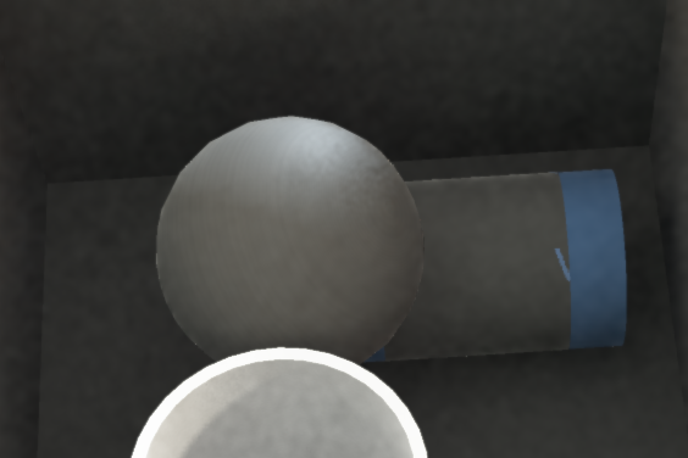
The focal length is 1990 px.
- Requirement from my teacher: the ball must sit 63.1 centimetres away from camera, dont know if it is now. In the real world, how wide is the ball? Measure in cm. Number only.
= 6.5
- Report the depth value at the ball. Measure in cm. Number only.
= 46.3
